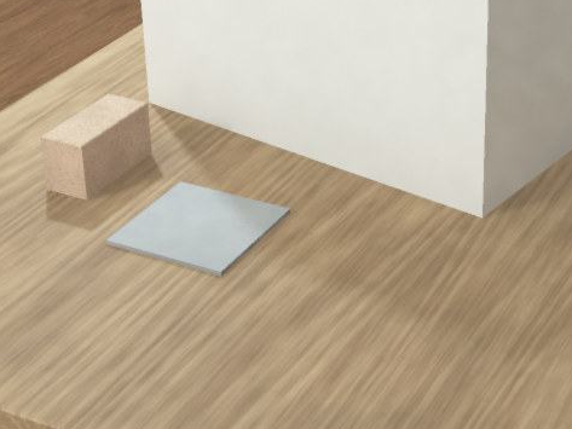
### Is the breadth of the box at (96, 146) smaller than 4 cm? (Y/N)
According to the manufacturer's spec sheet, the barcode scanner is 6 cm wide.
N

